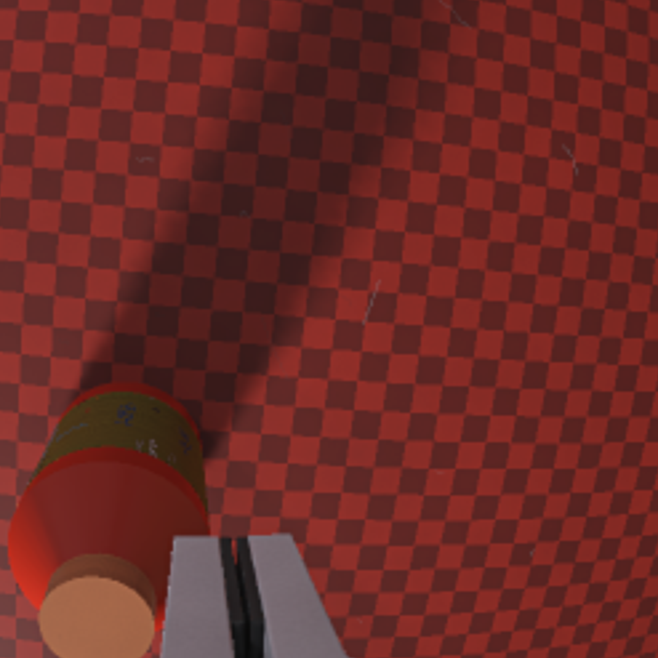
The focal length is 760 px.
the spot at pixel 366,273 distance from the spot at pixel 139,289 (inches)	3.6
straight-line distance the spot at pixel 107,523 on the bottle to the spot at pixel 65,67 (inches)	7
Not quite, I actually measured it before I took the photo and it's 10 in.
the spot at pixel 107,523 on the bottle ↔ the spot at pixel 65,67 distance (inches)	10
